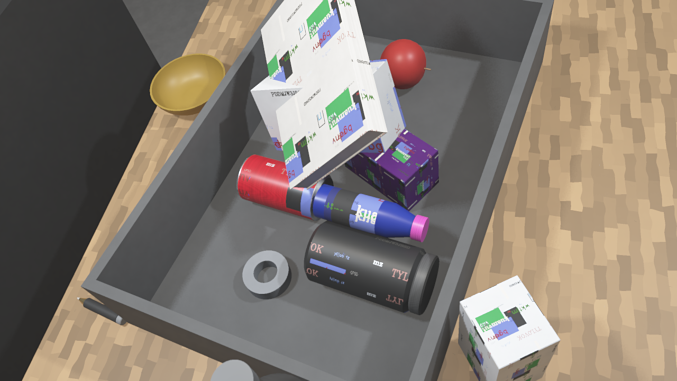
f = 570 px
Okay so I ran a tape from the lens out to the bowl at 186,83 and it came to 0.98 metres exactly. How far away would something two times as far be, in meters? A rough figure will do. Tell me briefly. It works out to 1.96 metres.
